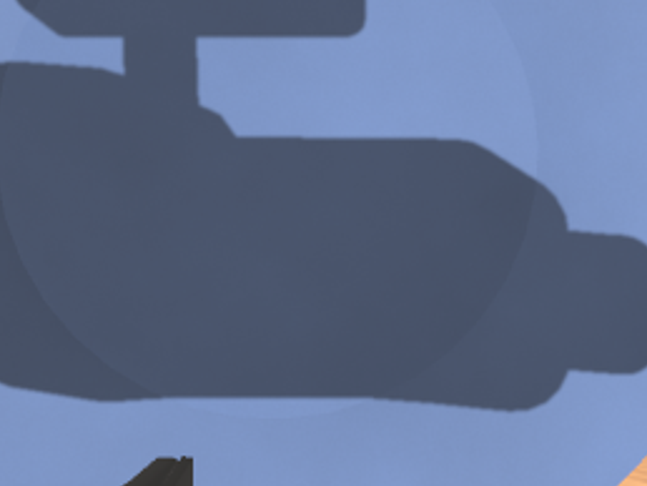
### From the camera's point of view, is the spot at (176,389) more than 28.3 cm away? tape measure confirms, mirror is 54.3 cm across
no

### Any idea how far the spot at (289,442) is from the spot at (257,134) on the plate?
7.9 cm

